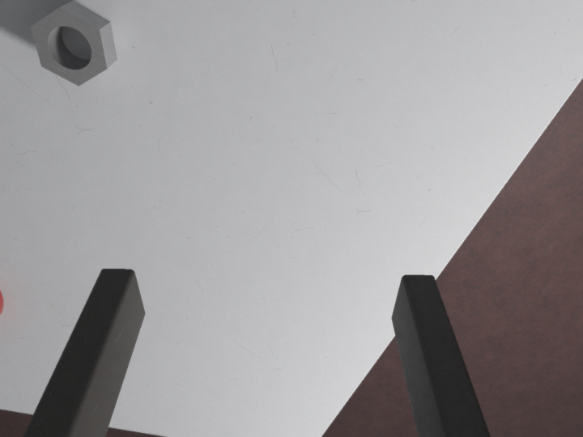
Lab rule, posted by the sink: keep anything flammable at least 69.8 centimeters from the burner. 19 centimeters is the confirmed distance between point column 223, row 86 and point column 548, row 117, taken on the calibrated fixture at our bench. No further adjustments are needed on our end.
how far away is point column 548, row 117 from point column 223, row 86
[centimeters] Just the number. 19
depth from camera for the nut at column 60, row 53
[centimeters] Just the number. 23.1
